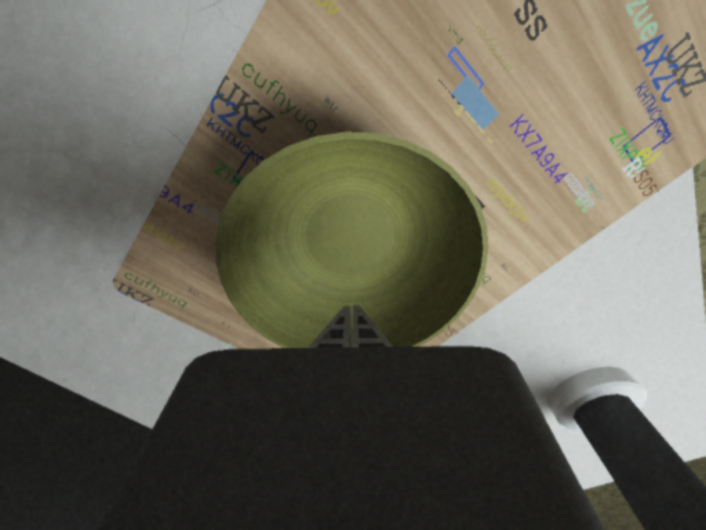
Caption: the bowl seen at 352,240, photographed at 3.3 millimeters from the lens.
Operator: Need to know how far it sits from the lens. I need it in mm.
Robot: It looks closer to 221 millimeters, so I'd double-check that 3.3 millimeters.
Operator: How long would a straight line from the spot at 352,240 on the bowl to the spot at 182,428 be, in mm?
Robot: about 160 millimeters
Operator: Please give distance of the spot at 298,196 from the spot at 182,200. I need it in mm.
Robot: about 79 millimeters
